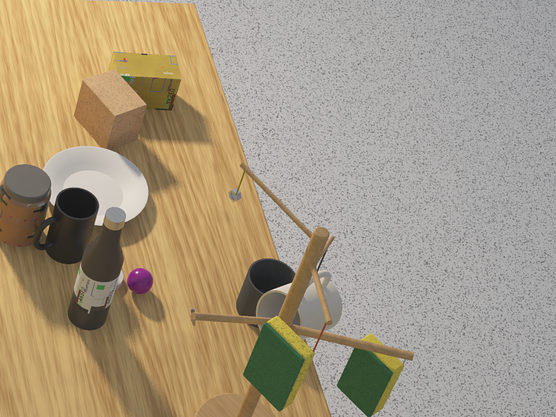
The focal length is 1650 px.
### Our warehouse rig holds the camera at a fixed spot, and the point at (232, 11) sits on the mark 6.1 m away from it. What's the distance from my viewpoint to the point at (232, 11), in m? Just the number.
6.1

